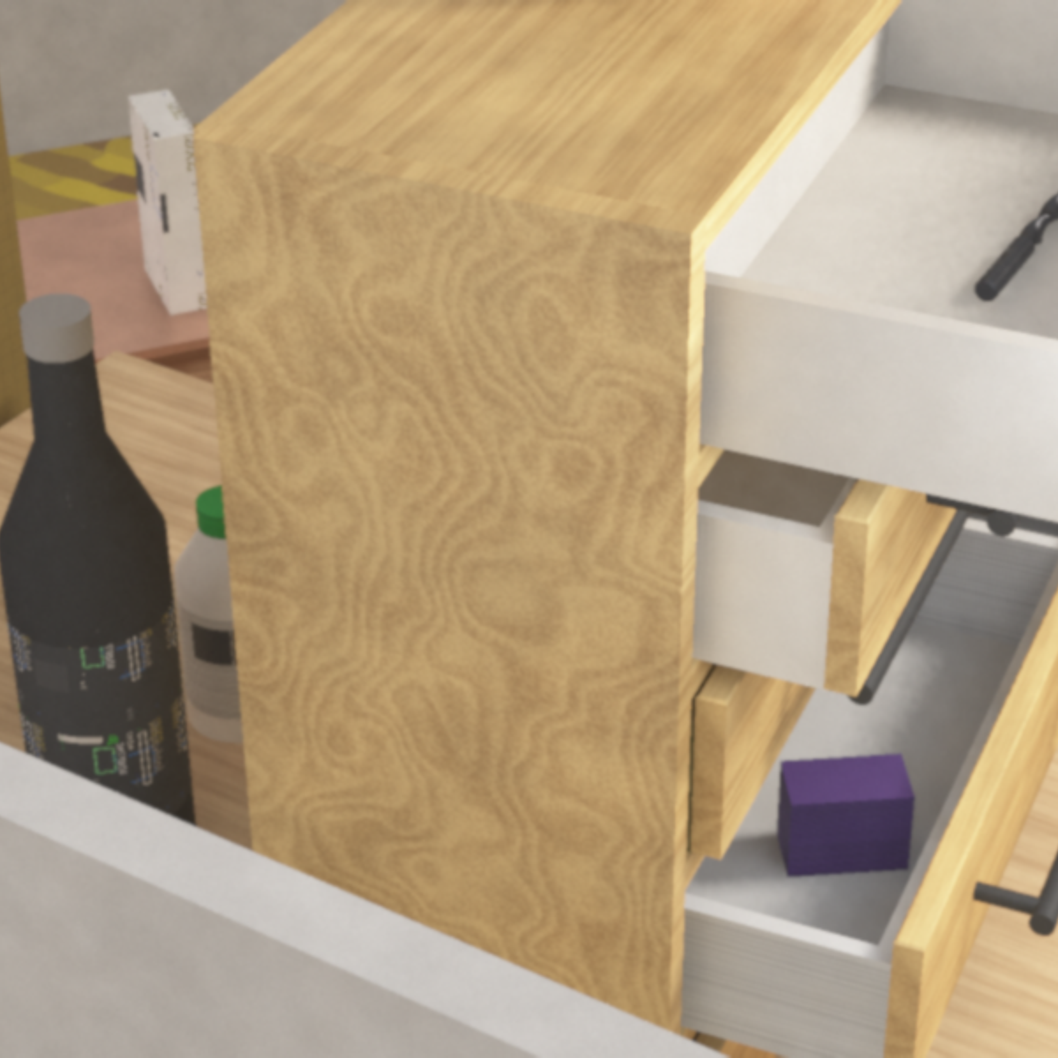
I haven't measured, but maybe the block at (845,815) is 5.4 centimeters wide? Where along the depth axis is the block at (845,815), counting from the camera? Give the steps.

Real size ≈ 5.7 cm
Opposite edges: (777, 819), (913, 811)
Apparent size = √((913 - 777)² + (819 - 811)²) = 136 px
Focal length ≈ 2750 px
Distance from the camera = focal length × real size / apparent size = 2750 × 5.7 / 136 = 115.3 cm
